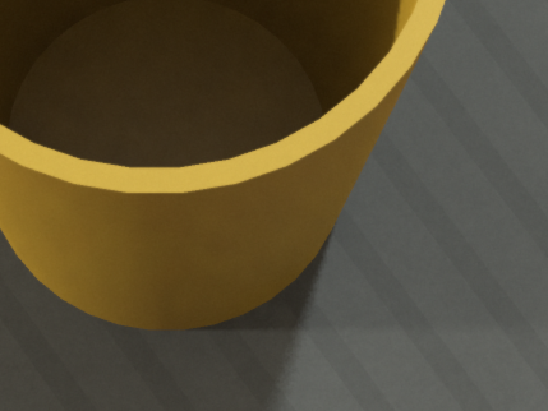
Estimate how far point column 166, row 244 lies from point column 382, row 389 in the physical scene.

~7 centimetres

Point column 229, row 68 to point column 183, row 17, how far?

~1 centimetre

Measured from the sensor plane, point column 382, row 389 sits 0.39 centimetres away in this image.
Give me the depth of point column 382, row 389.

Roughly 59 centimetres. The 0.39 centimetres figure must have the wrong number or unit.

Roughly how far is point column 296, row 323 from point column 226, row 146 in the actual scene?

~3 centimetres

